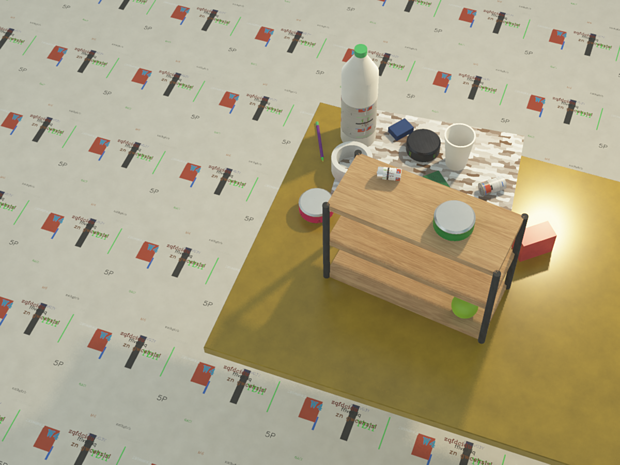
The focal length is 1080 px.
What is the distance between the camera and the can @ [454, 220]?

219 cm

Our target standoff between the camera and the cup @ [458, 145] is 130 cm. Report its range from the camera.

265 cm

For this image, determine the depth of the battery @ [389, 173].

227 cm

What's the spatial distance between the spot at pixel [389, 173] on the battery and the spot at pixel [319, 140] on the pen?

47 cm

